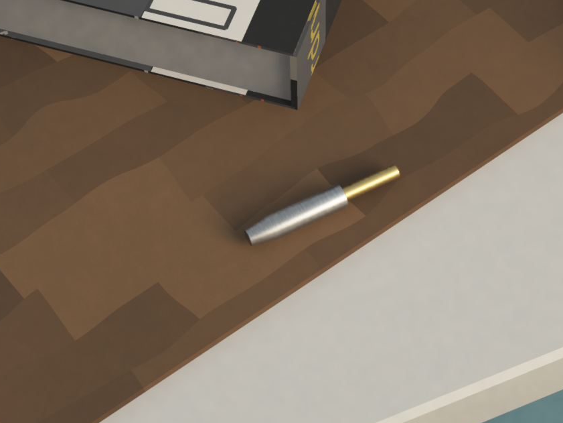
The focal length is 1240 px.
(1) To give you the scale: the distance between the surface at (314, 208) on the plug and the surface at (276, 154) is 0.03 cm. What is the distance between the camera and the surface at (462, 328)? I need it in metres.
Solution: approximately 0.33 m
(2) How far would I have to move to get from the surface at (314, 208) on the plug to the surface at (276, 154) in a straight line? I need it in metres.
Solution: That 0.03 cm doesn't fit this picture. I'd estimate 0.03 m.
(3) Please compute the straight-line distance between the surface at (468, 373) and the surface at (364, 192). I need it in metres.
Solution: approximately 0.06 m
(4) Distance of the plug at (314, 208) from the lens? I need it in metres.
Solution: approximately 0.34 m
